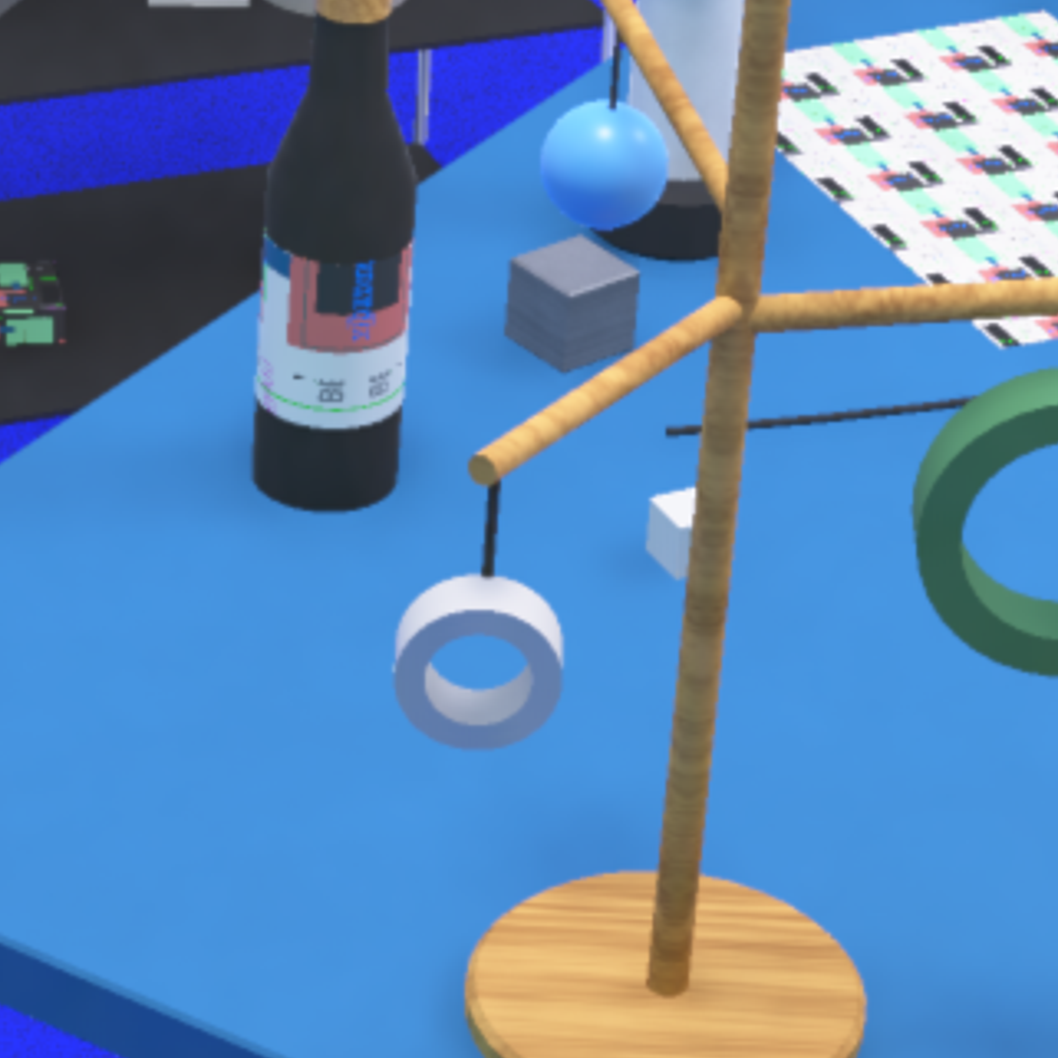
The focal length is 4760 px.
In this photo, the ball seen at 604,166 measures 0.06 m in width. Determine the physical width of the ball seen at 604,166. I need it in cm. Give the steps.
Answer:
Physical span = 6.0 cm (given)
No estimate is needed, so the answer is 6.0 cm.
